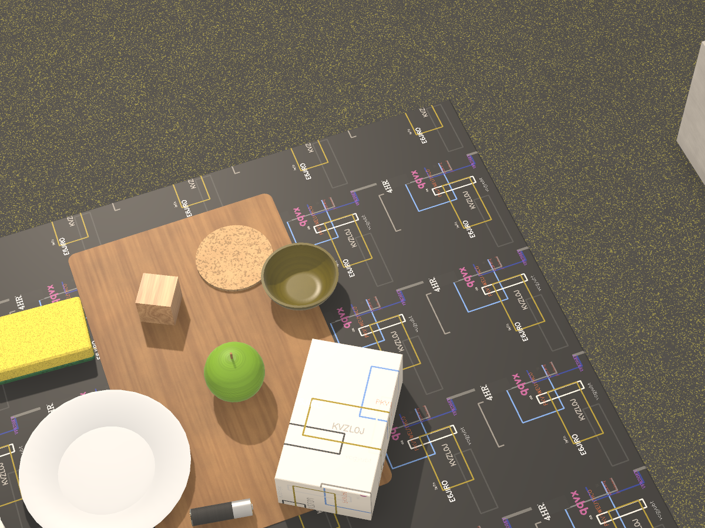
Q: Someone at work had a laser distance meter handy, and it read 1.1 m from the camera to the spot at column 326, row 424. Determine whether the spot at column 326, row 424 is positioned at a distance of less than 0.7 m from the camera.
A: No.
